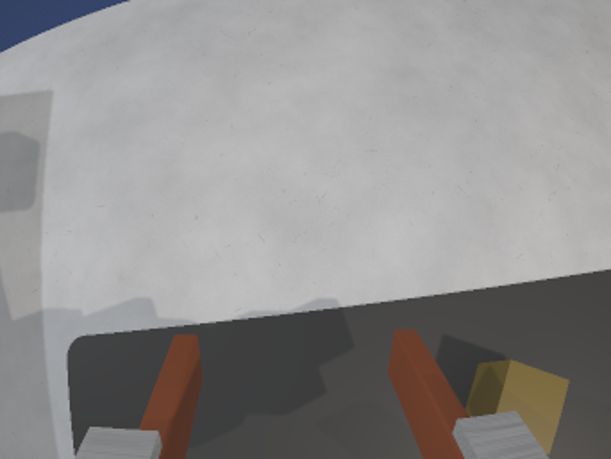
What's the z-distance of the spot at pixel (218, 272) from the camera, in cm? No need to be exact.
About 21cm.
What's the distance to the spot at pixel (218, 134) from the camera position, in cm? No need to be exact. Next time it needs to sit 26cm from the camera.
Approximately 24cm.
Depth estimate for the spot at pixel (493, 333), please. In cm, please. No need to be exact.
I'd estimate 20cm.
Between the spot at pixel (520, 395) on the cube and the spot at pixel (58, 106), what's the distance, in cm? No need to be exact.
I get 34cm.
